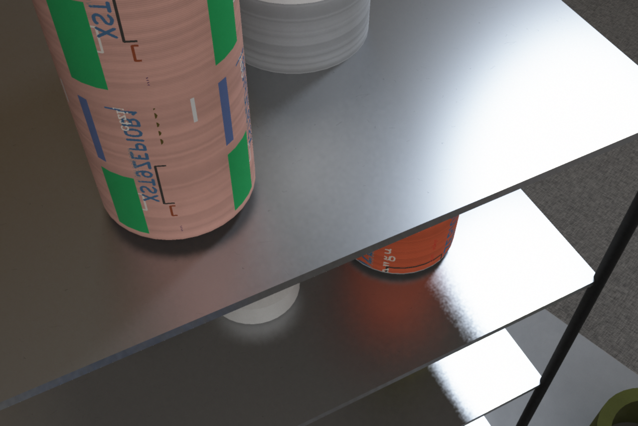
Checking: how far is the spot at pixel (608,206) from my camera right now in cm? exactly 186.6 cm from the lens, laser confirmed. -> 186.6
